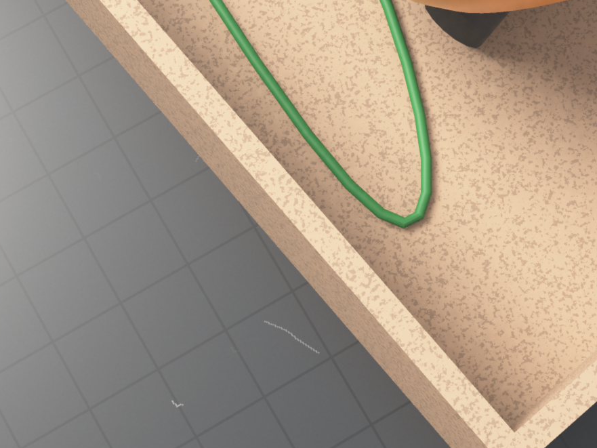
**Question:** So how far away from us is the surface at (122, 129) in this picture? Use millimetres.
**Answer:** 491 mm

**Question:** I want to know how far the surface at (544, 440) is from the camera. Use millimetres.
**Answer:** 392 mm

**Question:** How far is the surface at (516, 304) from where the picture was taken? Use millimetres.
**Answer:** 473 mm

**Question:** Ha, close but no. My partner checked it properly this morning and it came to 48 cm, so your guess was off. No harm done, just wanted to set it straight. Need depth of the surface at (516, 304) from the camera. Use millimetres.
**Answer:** 480 mm

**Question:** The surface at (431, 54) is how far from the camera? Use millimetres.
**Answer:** 499 mm

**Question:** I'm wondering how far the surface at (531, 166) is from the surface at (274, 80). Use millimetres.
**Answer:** 94 mm

